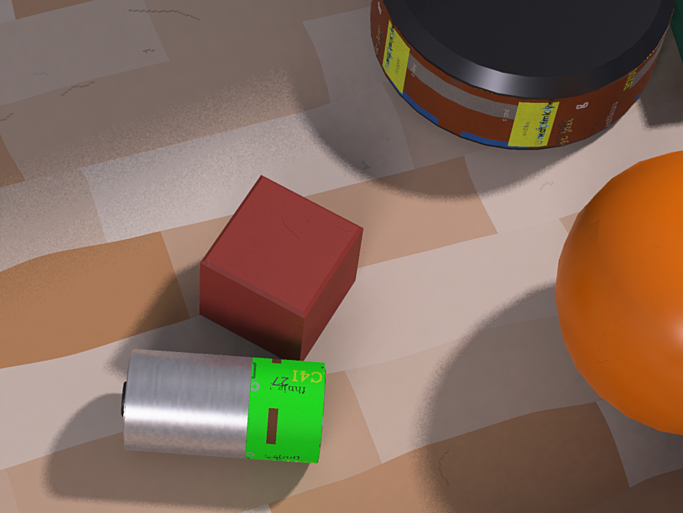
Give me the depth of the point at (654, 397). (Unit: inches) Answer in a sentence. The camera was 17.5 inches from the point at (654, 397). The point at (654, 397) has a depth from the camera of 17.5 inches.
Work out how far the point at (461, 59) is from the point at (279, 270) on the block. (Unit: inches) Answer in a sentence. The straight-line distance between the point at (279, 270) on the block and the point at (461, 59) is 2.9 inches.
